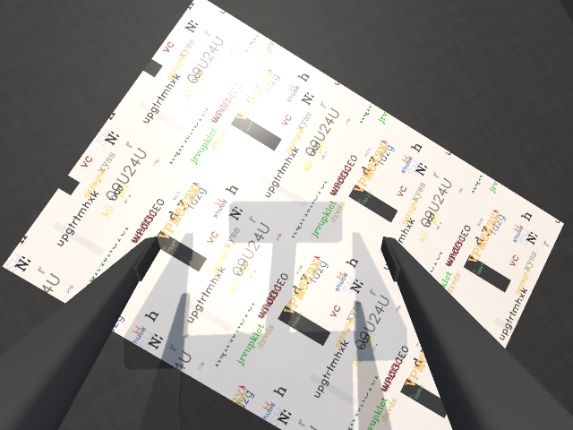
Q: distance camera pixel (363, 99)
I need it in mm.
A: 207 millimeters
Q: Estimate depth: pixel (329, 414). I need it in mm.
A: 187 millimeters
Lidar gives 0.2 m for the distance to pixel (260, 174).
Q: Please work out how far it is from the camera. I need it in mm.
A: 200 millimeters
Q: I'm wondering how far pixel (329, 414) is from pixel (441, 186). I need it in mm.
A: 167 millimeters
